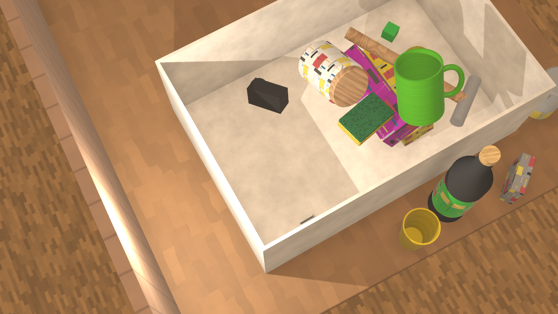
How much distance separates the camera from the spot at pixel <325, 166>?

136.1cm

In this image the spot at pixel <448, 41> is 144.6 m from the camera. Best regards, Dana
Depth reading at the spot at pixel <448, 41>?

That 144.6 m doesn't fit this picture. I'd estimate 144.6cm.

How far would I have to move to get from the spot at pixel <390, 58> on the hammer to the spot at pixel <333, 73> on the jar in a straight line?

15.8cm

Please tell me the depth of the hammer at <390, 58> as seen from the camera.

128.1cm

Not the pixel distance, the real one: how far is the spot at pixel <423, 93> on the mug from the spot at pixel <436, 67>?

6.9cm

